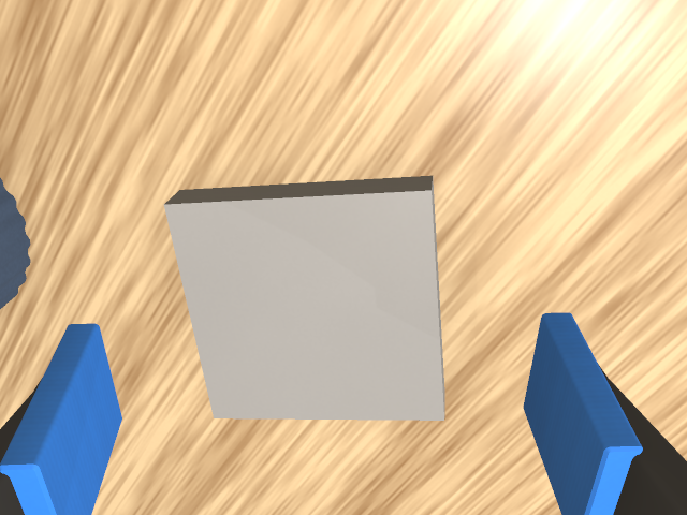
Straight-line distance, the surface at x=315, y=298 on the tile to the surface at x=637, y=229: 0.067 m.
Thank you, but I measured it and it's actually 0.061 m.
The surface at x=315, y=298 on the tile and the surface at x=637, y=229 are 0.061 m apart.
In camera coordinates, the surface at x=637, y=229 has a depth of 0.123 m.
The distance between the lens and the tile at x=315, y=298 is 0.129 m.
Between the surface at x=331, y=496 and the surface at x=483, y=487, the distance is 0.036 m.
